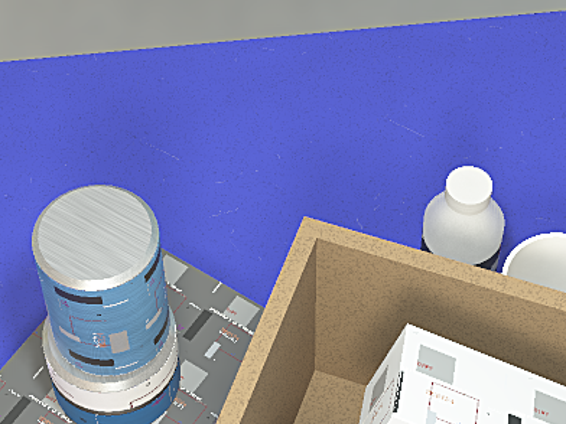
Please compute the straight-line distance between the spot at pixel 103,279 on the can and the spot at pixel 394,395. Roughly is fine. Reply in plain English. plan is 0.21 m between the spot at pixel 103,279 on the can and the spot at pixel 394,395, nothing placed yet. Going straight from the spot at pixel 103,279 on the can to the spot at pixel 394,395 covers 0.18 m.
